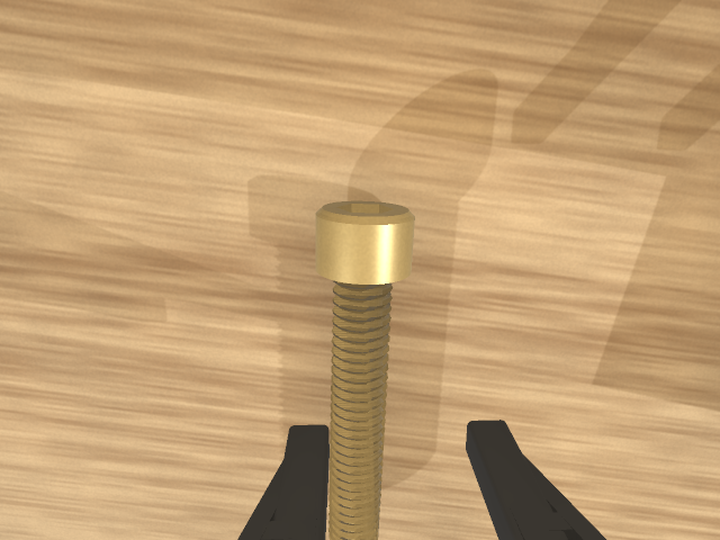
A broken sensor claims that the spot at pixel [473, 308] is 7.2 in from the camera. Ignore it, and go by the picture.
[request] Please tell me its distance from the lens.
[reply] 5.6 in.
